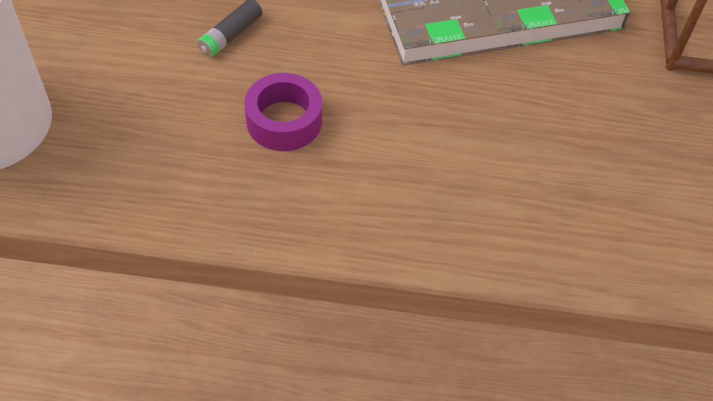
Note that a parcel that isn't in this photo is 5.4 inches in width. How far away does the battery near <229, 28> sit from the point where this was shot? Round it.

Around 23 inches.

